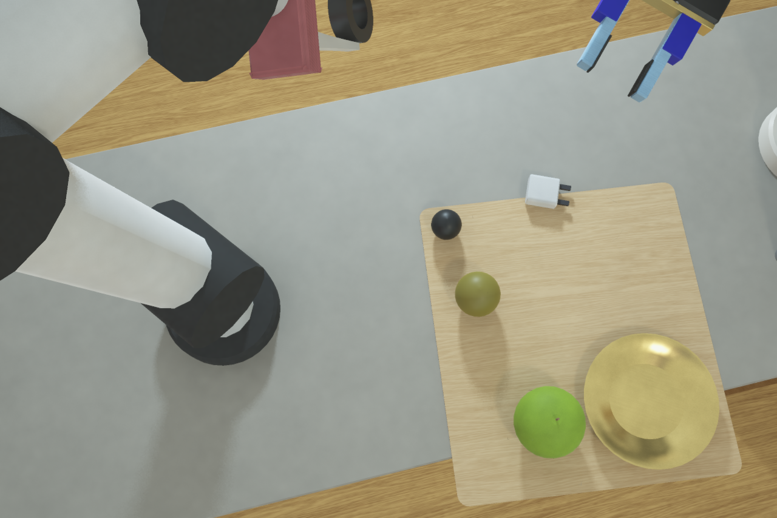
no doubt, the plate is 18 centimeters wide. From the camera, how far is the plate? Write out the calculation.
Physical size ≈ 18.0 cm (from the question)
Opposite edges: (599, 353), (704, 449)
Apparent size = √((704 − 599)² + (449 − 353)²) = 142 px
Focal length ≈ 720 px
Depth = focal length × physical size / apparent size = 720 × 18.0 / 142 = 91.3 cm
